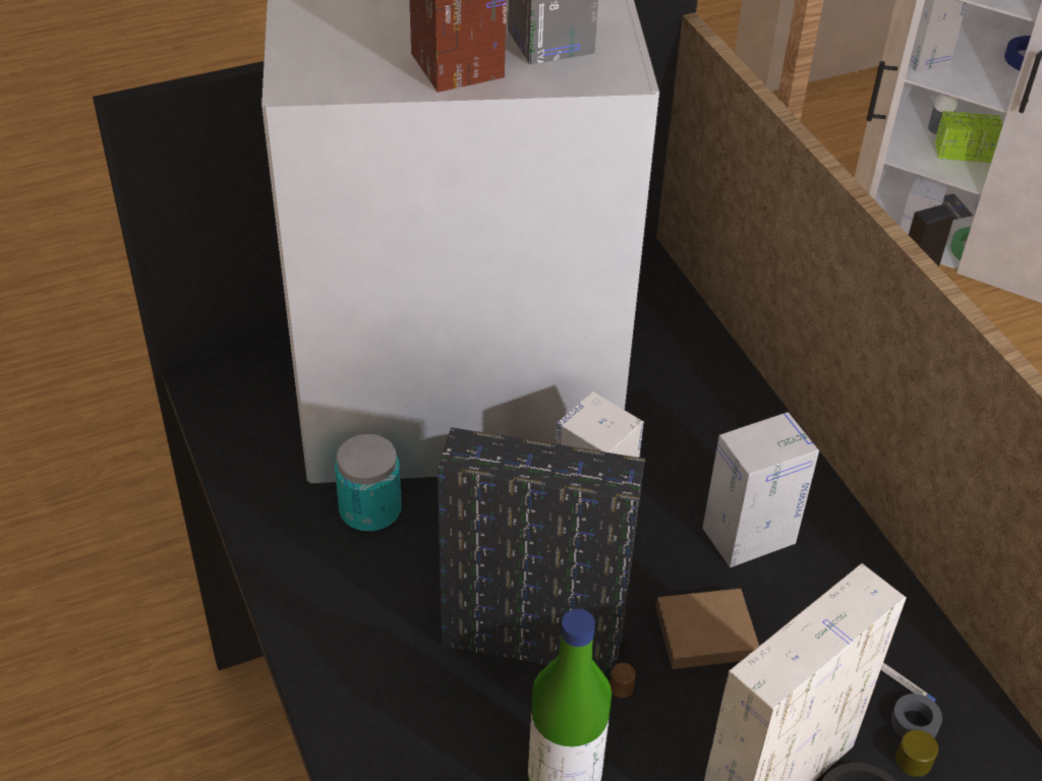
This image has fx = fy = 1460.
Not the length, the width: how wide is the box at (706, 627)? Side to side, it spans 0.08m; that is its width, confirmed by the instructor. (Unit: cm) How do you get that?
True size ~ 8.0 cm (given)
So the width is 8.0 cm.
